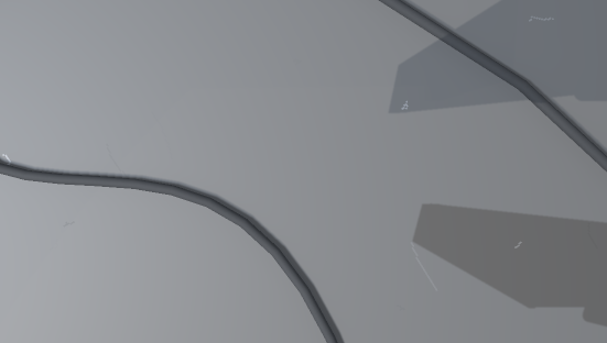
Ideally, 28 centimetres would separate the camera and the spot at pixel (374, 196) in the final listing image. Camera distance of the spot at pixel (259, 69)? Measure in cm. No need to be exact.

20 centimetres

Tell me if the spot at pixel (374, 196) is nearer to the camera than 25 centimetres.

yes

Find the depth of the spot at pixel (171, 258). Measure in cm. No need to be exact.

21 centimetres

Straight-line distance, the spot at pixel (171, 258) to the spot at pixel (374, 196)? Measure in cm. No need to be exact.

8 centimetres

